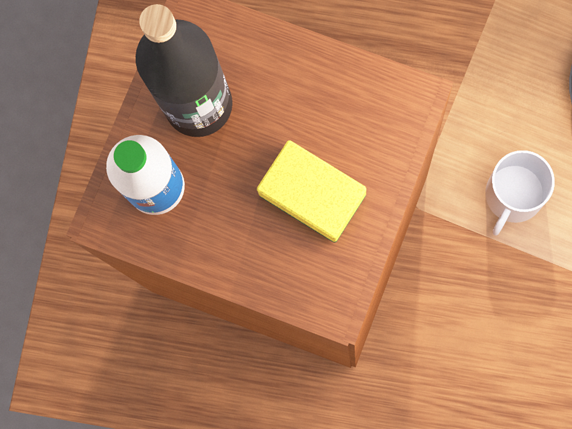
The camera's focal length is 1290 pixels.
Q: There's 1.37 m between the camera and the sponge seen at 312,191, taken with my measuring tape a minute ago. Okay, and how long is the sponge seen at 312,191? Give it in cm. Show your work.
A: Distance from the camera ≈ 137.0 cm (as stated)
Edge pixels: (271, 166), (352, 216)
Span in the image = sqrt((352 - 271)^2 + (216 - 166)^2) = 95 px
True span = distance from the camera * span in the image / focal length = 137.0 * 95 / 1290 = 10.1 cm
